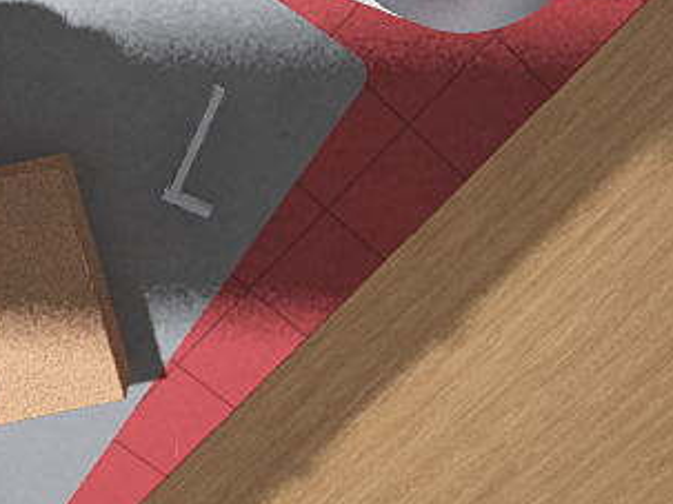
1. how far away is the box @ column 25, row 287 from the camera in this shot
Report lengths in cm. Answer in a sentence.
The distance between the lens and the box @ column 25, row 287 is 36.4 cm.
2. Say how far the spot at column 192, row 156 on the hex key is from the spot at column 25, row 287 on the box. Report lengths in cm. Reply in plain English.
Straight-line distance, the spot at column 192, row 156 on the hex key to the spot at column 25, row 287 on the box: 9.6 cm.
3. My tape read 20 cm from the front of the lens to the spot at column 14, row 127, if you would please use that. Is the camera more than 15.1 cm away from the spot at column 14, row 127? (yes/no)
Yes
